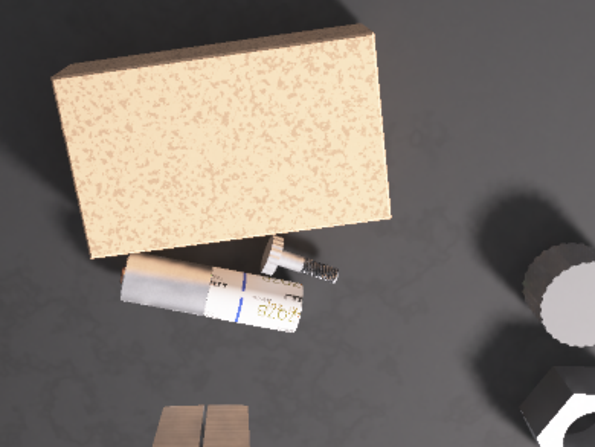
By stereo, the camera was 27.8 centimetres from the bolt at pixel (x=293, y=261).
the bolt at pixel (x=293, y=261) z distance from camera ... 27.8 centimetres
